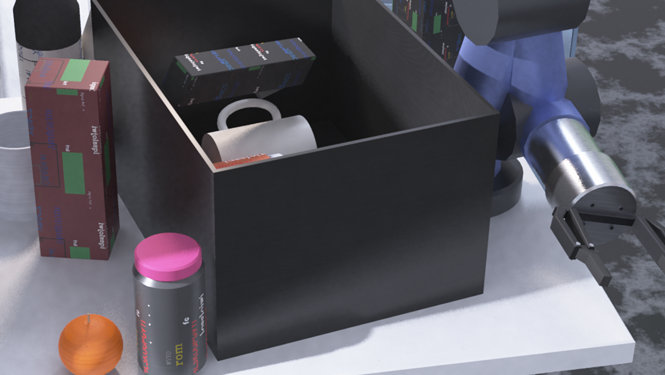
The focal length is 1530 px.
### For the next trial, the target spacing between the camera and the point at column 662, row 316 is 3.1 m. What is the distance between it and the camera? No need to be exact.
Around 2.6 m.

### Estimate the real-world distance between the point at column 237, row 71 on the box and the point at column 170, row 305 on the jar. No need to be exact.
Around 0.3 m.

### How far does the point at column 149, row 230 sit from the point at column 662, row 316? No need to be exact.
Around 1.2 m.

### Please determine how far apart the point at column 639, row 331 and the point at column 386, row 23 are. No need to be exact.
Around 1.1 m.

